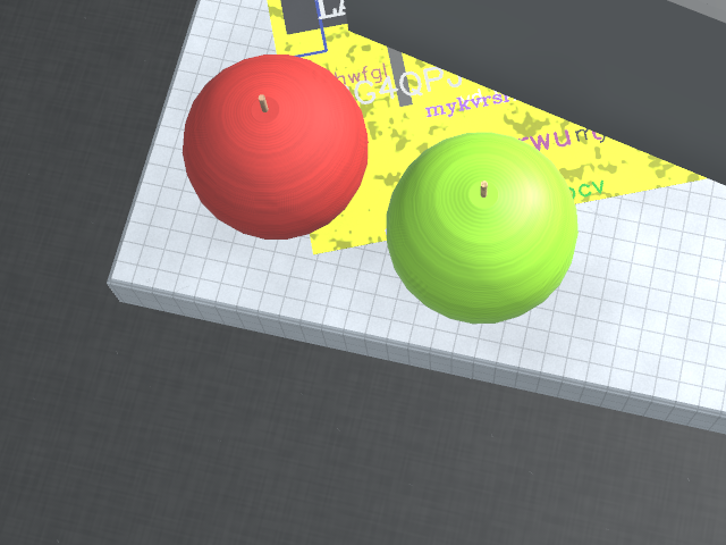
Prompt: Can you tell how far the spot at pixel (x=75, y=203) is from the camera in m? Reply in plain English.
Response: Looks like 1.481 m.

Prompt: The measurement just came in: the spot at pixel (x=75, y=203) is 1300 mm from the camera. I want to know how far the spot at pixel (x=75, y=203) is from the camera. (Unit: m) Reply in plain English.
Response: It's 1.3 m away.

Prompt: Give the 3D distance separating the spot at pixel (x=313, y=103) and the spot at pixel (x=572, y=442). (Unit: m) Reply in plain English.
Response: Straight line: 0.793 m.

